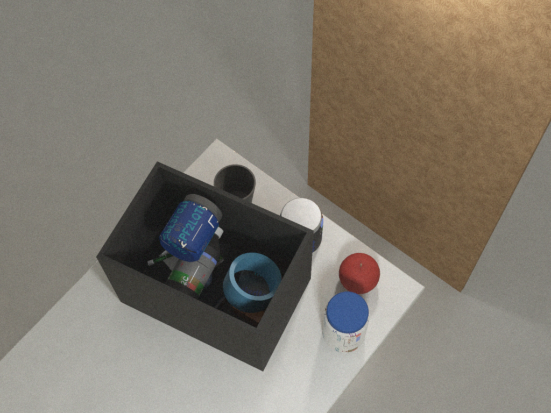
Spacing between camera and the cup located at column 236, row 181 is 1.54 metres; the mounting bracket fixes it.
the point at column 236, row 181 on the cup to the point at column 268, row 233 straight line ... 0.19 metres
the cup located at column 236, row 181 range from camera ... 1.54 metres
